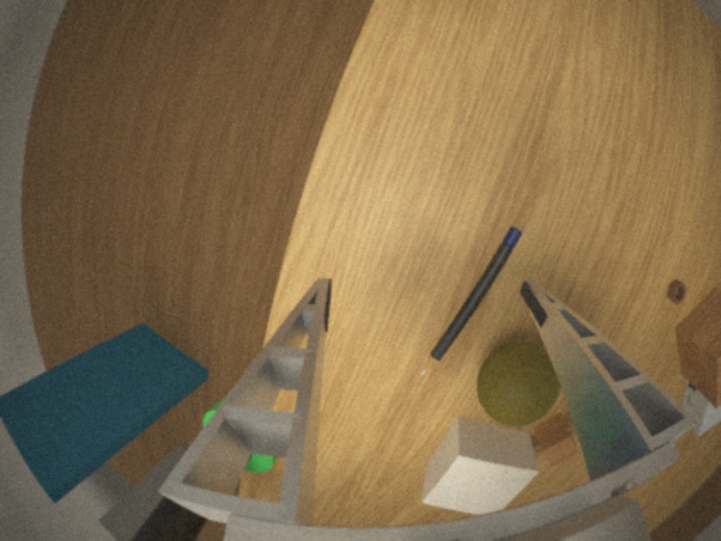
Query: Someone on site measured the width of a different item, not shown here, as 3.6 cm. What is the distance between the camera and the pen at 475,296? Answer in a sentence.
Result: The range from the camera to the pen at 475,296 is 18.3 cm.
